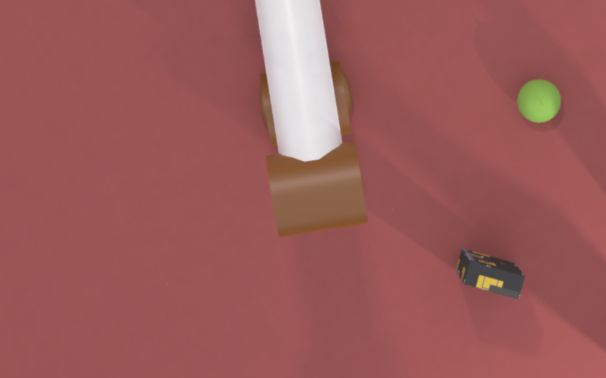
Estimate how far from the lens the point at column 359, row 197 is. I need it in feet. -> 10
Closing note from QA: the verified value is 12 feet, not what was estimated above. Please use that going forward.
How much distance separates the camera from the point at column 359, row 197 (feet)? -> 12
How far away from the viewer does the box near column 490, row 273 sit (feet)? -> 14
